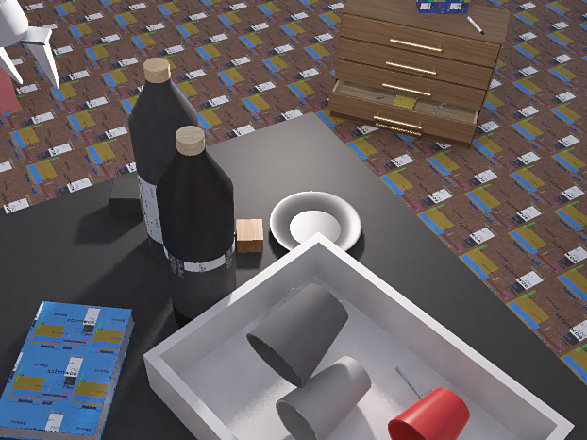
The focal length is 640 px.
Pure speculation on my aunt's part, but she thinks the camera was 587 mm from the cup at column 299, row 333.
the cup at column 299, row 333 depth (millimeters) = 717
